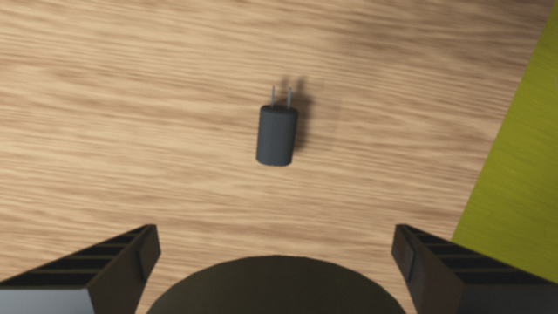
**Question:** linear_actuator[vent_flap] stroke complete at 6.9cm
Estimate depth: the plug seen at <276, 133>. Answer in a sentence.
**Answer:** The range from the camera to the plug seen at <276, 133> is 23.8cm.

